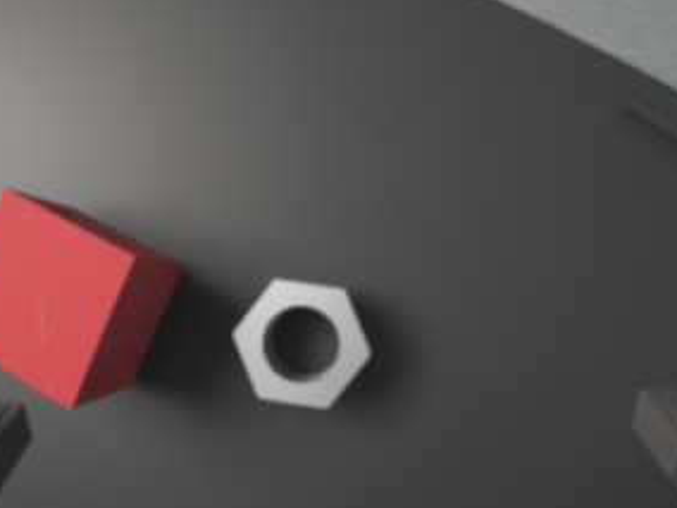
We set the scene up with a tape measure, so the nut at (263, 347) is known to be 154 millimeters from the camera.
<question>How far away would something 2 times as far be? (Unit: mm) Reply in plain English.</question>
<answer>Going by the figure you gave, it's 308 millimeters.</answer>
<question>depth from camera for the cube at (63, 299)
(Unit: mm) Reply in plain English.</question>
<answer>133 millimeters.</answer>
